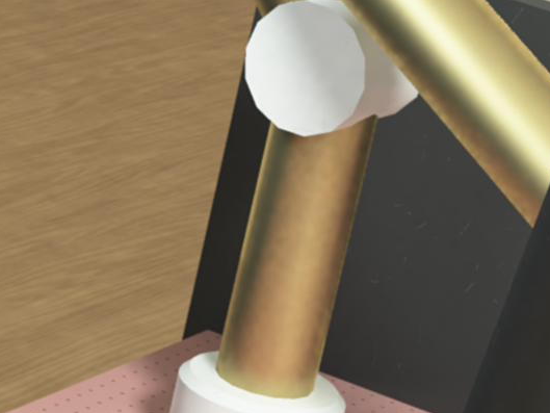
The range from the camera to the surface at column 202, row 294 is 1.67 m.
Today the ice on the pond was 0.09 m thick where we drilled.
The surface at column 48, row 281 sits 4.07 m from the camera.
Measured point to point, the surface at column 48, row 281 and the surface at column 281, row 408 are 2.6 m apart.
